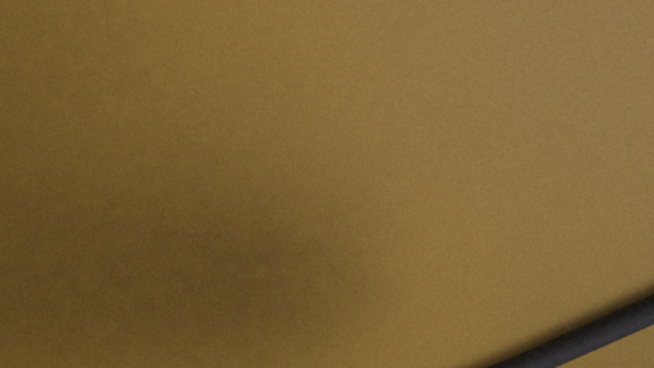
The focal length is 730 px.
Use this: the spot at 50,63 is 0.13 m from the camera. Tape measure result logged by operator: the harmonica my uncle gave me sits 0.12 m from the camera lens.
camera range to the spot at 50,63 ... 0.13 m.
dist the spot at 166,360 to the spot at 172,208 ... 0.04 m.
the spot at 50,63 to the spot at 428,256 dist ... 0.08 m.
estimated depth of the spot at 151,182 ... 0.14 m.
